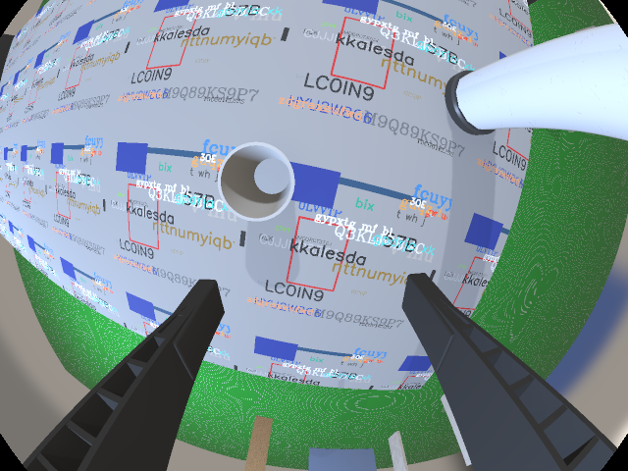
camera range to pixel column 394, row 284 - 30.9cm
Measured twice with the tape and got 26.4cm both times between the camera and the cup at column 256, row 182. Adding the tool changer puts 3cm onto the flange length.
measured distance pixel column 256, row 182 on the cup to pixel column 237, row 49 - 17.9cm
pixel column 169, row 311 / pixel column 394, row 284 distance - 37.7cm
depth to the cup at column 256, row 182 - 26.4cm
